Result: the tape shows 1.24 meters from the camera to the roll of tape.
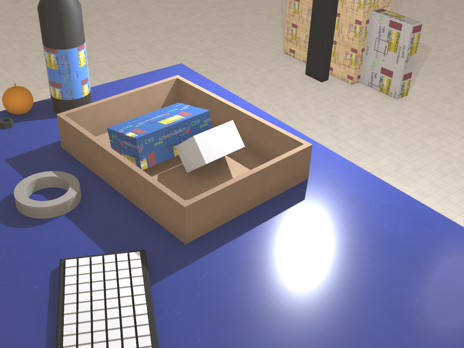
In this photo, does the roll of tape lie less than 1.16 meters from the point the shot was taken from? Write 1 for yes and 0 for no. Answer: 0
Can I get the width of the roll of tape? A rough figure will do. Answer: 0.13 meters wide.
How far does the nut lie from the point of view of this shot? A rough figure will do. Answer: That's 1.56 meters.
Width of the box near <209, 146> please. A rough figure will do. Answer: 0.07 meters
